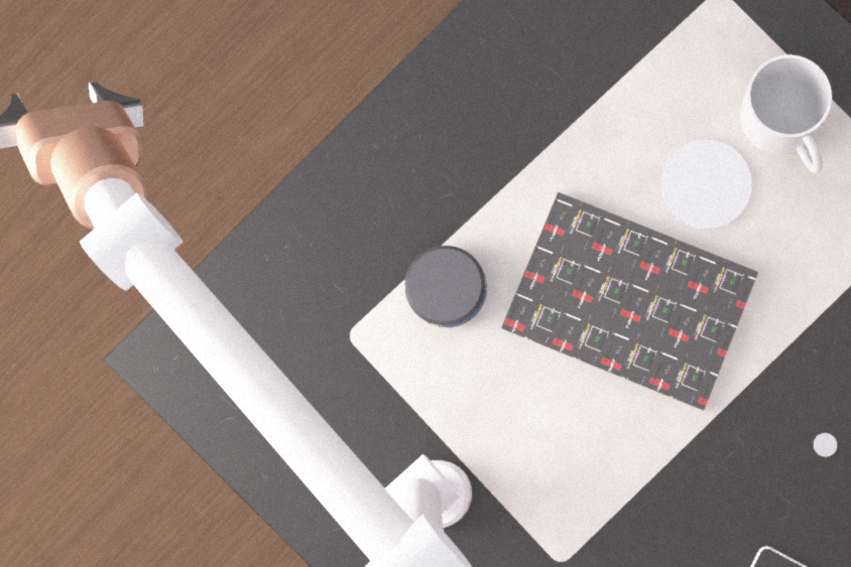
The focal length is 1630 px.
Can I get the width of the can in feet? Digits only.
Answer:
0.3
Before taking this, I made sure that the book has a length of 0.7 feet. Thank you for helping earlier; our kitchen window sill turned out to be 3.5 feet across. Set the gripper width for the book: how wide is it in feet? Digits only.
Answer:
0.5
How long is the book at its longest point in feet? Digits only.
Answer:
0.7
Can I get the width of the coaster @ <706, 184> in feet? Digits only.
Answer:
0.3
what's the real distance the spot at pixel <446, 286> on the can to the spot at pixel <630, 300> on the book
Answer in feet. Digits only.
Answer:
0.6
